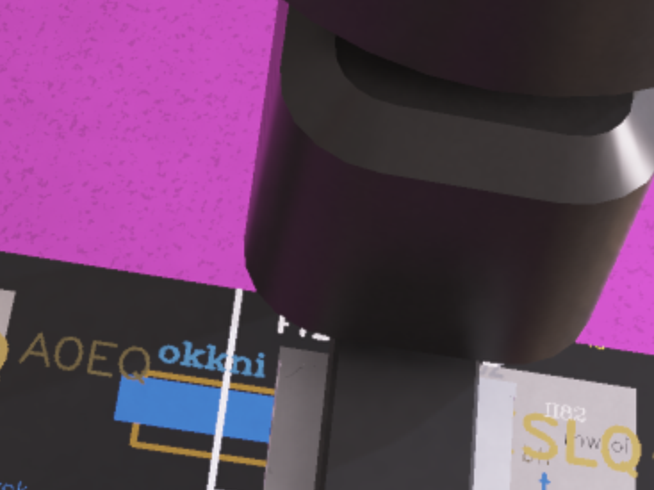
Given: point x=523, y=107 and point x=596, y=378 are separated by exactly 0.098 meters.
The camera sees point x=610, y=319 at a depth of 1.142 meters.
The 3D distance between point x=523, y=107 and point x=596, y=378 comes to 0.098 meters.
